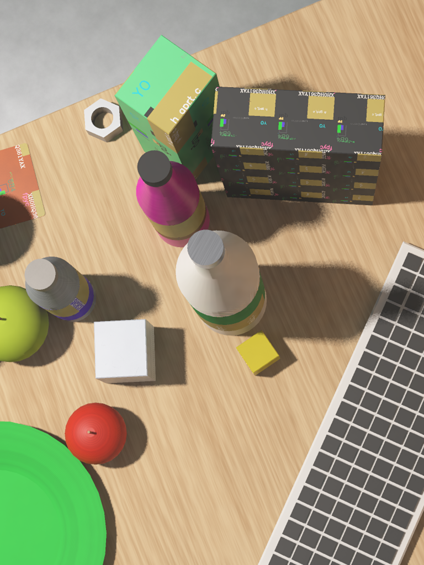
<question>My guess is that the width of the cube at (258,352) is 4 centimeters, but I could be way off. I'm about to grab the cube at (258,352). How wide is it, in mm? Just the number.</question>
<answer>32</answer>
